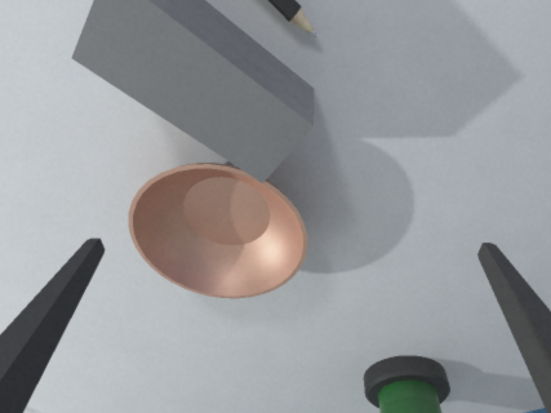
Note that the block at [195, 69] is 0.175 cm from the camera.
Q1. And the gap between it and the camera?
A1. 0.175 cm can't be right. It looks like about 0.175 meters.

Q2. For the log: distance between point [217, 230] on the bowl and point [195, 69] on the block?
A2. It comes to 0.146 meters.

